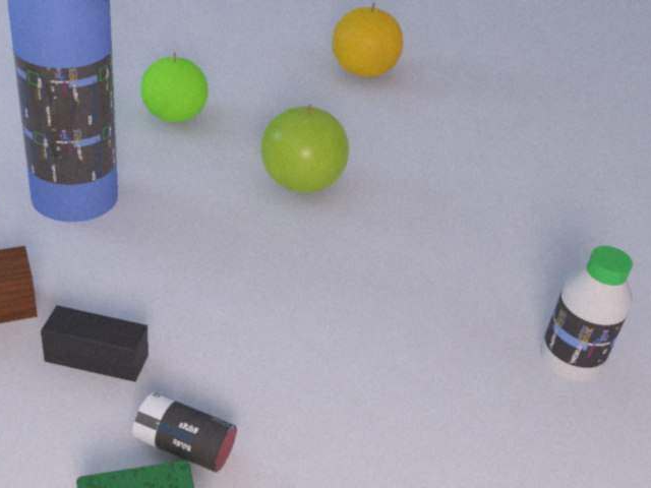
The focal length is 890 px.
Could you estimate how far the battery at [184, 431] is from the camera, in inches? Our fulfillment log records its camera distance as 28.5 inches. 28.5 inches
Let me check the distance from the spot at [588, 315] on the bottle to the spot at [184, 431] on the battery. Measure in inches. 14.9 inches
